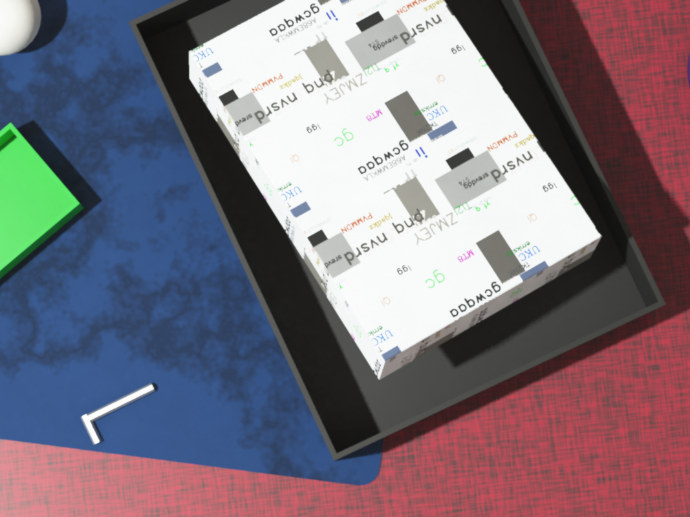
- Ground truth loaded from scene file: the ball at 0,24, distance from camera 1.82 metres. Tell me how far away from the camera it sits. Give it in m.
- 1.82 metres
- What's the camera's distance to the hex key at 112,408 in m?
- 1.85 metres
